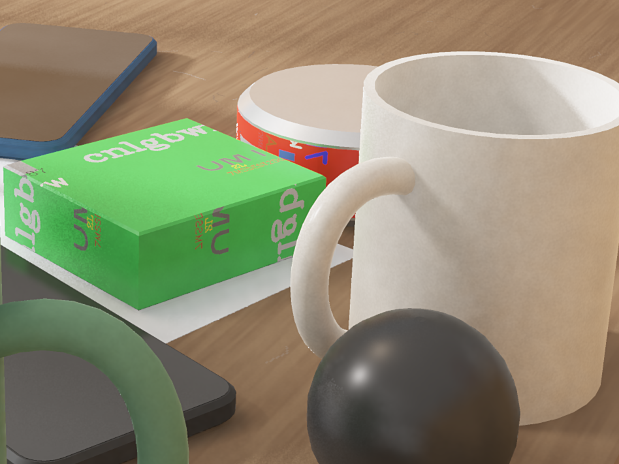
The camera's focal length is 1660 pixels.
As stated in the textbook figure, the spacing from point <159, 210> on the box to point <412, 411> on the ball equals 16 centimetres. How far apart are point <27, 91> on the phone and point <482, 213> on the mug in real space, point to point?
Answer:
29.3 centimetres
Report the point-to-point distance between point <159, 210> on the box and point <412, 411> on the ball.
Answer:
16 centimetres
